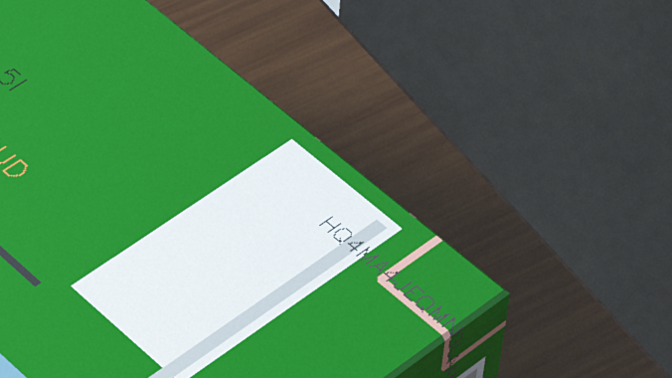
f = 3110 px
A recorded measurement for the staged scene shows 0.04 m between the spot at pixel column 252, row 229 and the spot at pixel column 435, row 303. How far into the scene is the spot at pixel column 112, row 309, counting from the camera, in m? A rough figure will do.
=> 0.6 m.
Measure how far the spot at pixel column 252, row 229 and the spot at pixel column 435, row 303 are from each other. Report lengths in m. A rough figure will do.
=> 0.04 m.
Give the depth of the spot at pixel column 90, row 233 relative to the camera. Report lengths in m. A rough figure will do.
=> 0.62 m.
